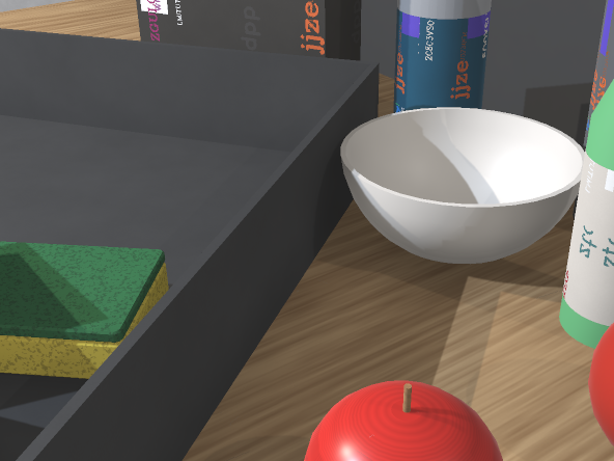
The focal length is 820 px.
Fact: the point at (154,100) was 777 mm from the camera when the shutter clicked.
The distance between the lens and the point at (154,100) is 777 mm.
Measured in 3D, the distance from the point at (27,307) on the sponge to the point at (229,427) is 139 mm.
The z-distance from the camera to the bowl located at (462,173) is 661 mm.
